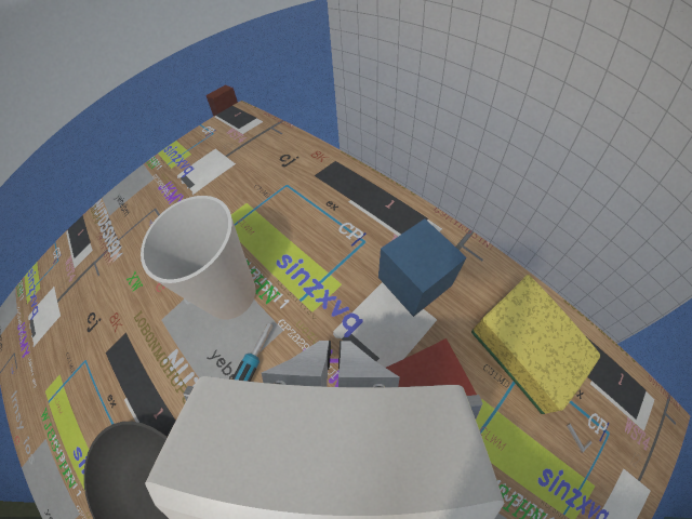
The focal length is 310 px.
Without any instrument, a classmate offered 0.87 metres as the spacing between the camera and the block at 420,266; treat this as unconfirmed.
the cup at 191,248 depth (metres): 0.279
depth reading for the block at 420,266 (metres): 0.256
